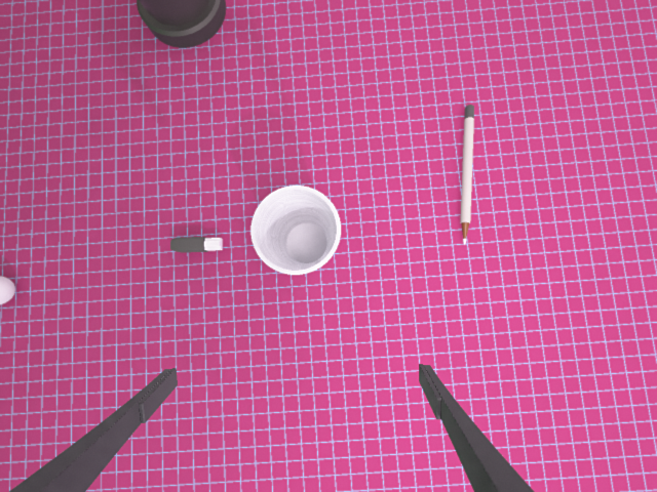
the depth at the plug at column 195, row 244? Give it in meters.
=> 0.315 meters
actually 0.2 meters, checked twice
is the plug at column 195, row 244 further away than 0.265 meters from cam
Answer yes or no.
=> no
